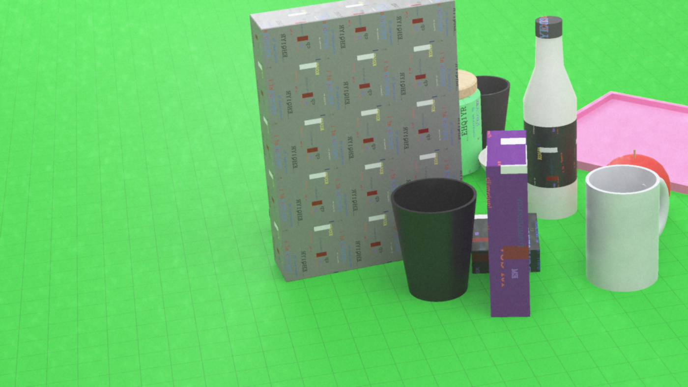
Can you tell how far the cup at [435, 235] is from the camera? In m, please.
About 1.46 m
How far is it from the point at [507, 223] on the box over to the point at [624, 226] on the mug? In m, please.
About 0.13 m
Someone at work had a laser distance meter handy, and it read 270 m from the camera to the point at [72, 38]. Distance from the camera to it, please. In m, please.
270 m can't be right. It looks like about 2.44 m.
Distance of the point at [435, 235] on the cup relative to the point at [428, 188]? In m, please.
About 0.08 m
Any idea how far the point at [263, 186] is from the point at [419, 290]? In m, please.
About 0.37 m
